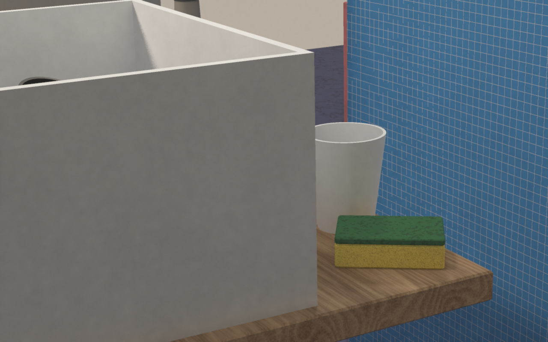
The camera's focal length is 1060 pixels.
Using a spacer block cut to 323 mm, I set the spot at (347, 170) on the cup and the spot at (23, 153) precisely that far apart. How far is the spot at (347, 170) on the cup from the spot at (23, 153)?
323 mm
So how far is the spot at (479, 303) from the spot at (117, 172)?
About 778 mm
